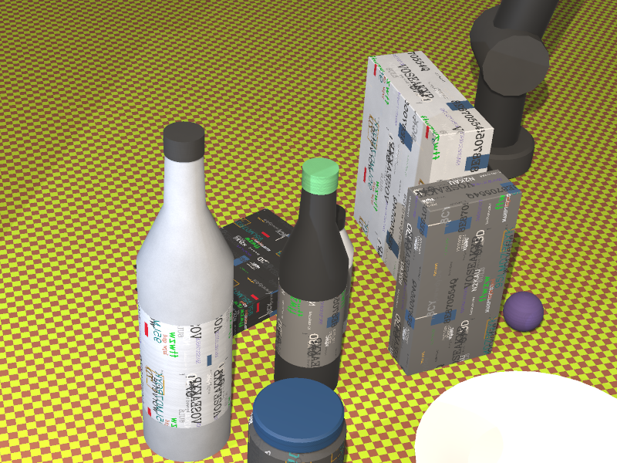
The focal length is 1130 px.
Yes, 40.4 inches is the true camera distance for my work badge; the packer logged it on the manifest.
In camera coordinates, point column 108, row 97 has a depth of 58 inches.
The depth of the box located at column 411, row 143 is 43 inches.
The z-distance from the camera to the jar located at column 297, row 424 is 33.9 inches.
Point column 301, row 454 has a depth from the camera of 33.7 inches.
